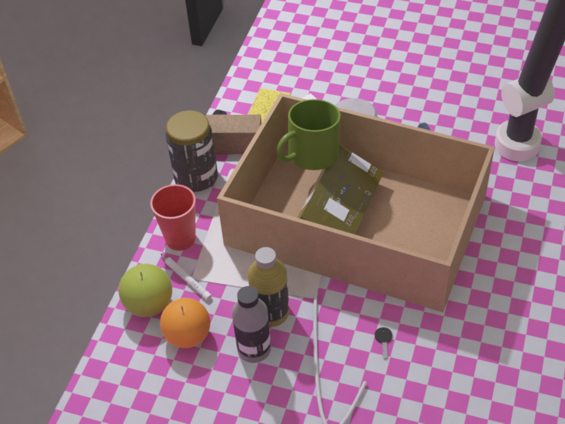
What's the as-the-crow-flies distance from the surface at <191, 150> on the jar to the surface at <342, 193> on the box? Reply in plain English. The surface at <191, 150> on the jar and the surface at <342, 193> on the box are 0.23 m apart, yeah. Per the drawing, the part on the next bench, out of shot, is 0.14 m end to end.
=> Using the given value, 0.23 m.
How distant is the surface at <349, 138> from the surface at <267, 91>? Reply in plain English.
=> 0.19 m
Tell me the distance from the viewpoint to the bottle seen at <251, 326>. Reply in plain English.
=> 1.19 m from the camera.
